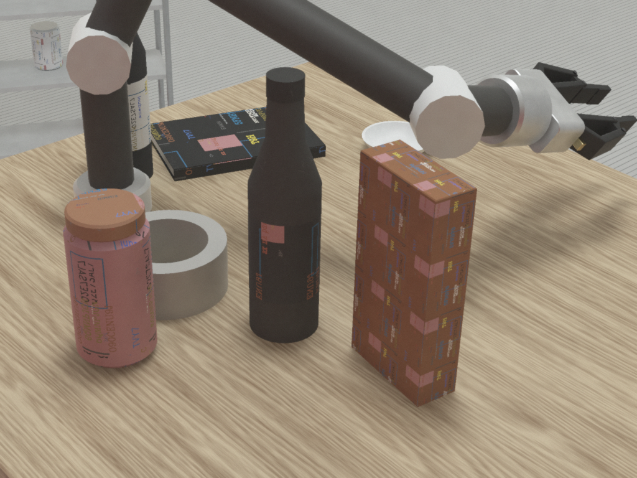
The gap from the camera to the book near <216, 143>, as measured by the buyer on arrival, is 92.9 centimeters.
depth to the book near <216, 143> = 92.9 centimeters.
